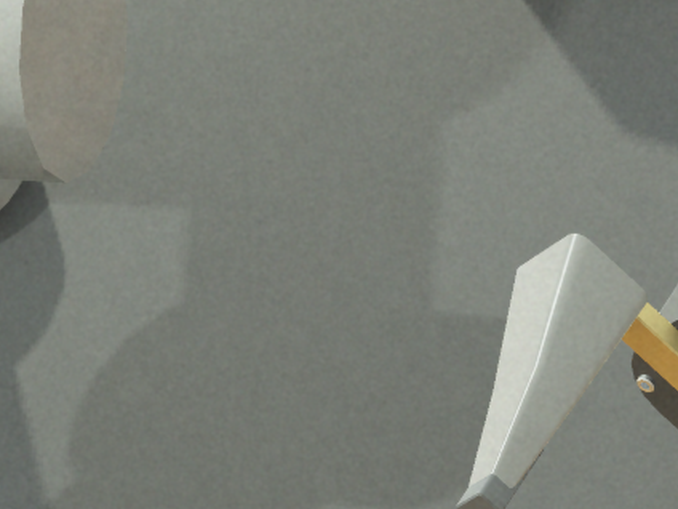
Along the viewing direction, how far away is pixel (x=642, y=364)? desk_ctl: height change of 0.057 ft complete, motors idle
4.7 ft.

